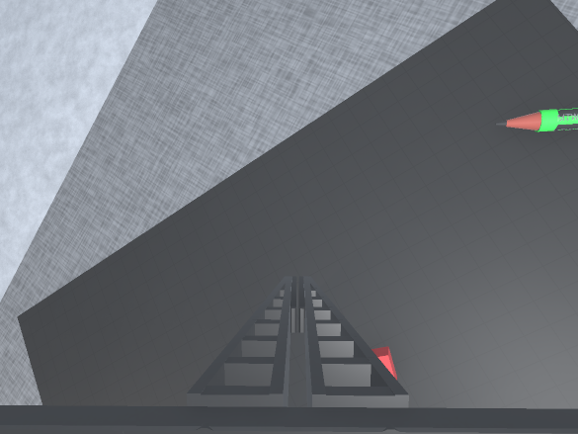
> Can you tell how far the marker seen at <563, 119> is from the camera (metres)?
~0.208 metres
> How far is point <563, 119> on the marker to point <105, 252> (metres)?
~0.4 metres
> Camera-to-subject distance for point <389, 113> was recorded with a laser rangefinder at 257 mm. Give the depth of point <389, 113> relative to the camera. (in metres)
0.257 metres
